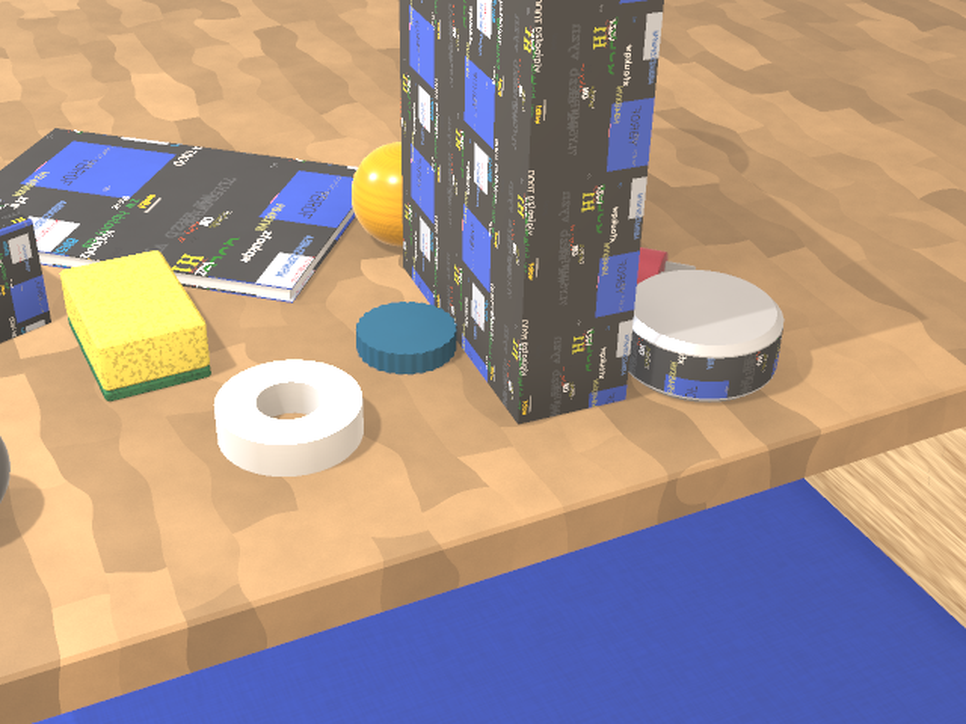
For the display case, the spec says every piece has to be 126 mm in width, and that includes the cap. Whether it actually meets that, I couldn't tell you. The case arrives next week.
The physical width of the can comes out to 75 mm.
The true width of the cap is 52 mm.
